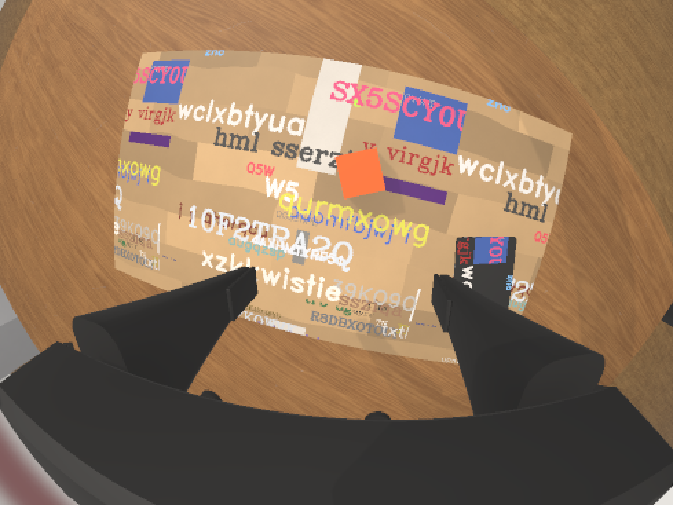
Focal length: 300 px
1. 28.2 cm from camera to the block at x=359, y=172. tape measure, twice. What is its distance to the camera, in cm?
28.2 cm
